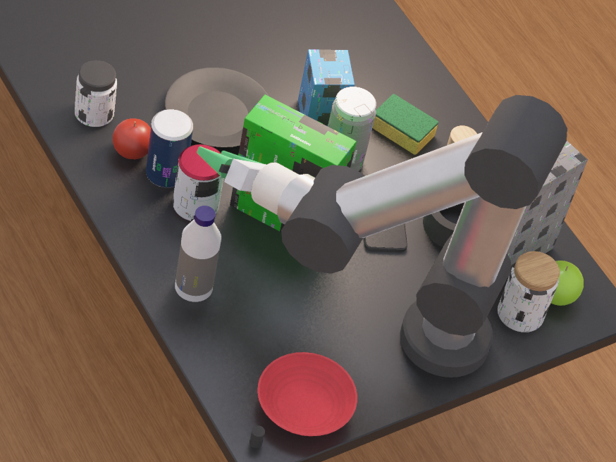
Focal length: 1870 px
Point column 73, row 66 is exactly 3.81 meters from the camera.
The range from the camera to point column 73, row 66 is 3.81 meters.
